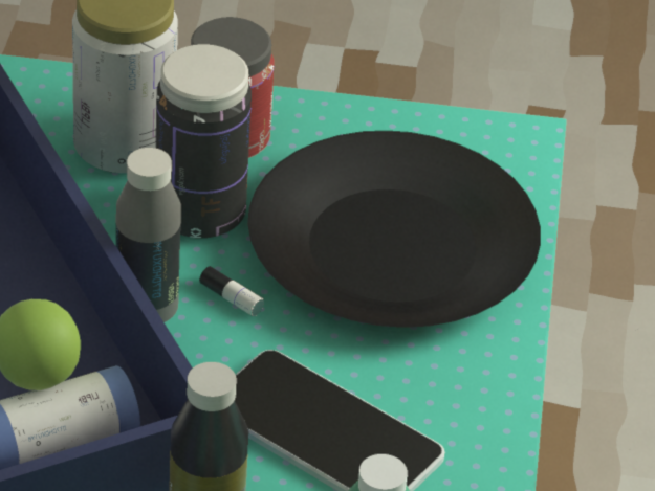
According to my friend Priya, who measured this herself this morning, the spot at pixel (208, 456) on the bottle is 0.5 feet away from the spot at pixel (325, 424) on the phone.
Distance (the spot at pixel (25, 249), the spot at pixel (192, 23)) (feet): 3.7
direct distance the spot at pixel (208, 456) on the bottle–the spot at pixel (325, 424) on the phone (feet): 0.5
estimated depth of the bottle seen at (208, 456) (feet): 4.7
